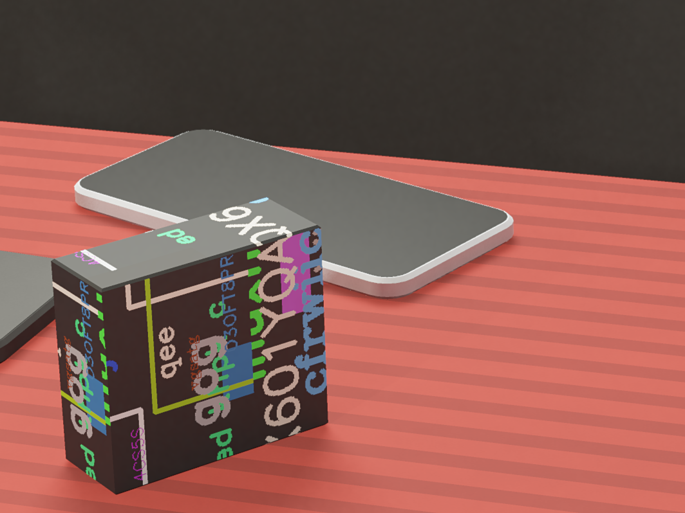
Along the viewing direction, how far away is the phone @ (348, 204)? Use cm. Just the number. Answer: 113.3
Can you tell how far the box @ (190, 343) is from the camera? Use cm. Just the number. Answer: 94.7
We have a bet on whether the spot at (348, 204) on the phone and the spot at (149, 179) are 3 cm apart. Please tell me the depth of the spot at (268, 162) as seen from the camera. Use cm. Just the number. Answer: 117.4
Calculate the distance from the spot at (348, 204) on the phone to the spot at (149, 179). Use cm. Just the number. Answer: 8
